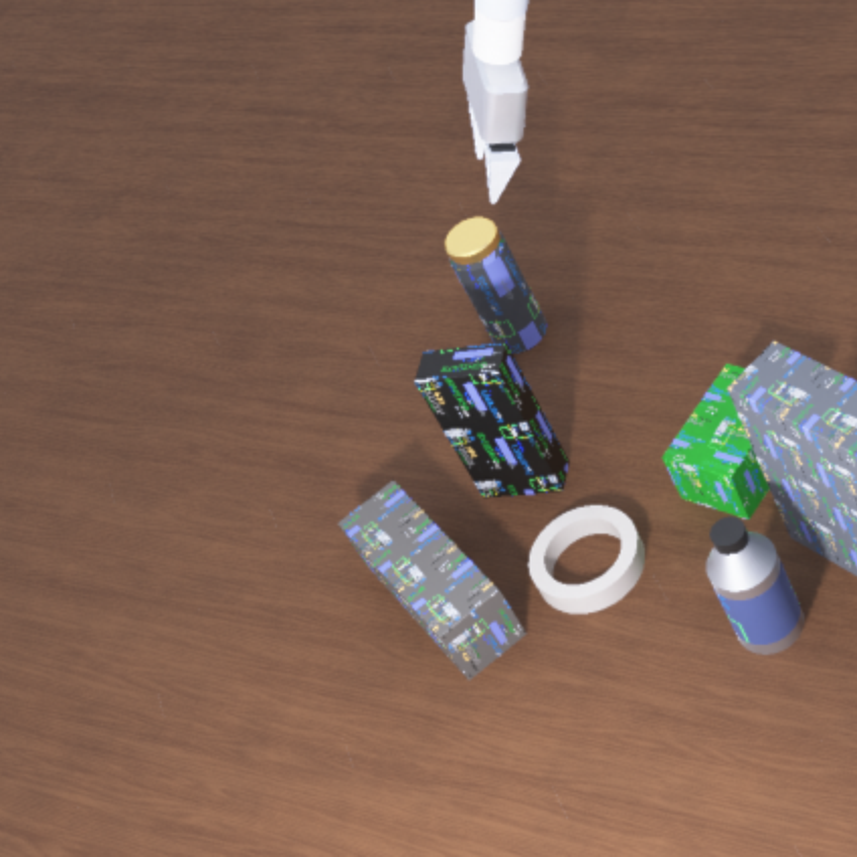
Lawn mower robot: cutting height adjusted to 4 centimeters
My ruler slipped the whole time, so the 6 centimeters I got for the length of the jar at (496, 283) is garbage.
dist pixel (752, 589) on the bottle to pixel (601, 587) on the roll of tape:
19 centimeters
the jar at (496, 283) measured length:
15 centimeters
